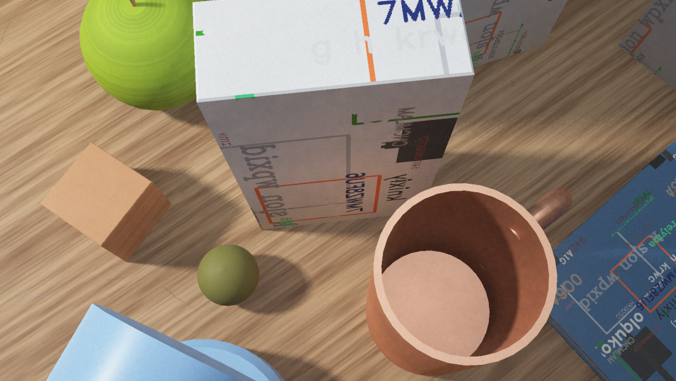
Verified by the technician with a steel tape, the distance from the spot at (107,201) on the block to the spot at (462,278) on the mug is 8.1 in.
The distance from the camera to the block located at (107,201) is 14.2 in.
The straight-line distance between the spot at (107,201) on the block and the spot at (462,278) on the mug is 8.1 in.
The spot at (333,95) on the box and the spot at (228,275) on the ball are 6.2 in apart.
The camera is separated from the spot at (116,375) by 8.1 in.
